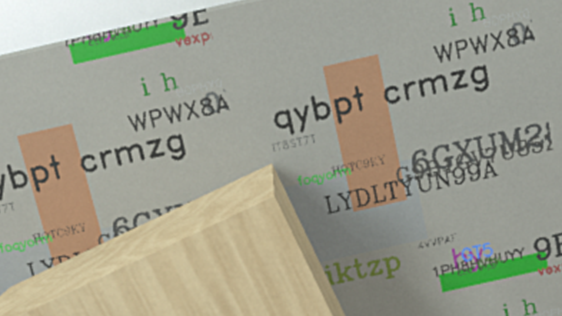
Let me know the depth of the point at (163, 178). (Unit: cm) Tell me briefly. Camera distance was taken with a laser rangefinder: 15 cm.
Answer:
The stated value is 15 cm.
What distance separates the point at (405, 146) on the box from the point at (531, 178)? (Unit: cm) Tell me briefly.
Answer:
3.1 cm
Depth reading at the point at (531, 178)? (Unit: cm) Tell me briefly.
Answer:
15.2 cm from the camera.
